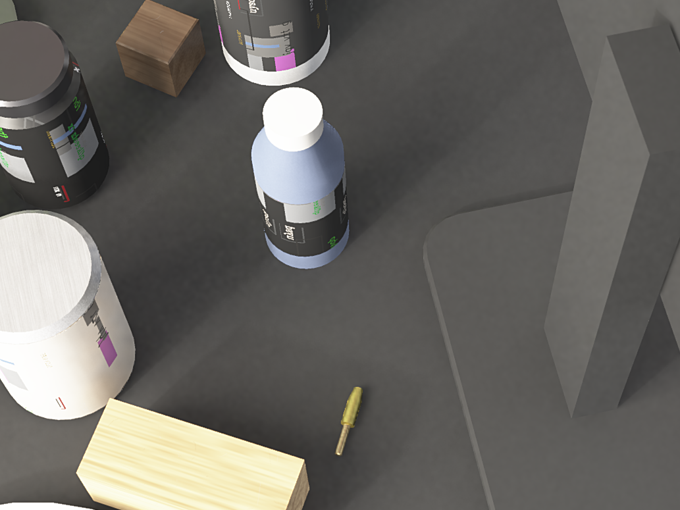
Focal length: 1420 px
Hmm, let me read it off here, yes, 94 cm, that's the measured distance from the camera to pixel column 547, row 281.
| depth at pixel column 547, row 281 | 94 cm |
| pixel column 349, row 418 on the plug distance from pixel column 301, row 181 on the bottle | 16 cm |
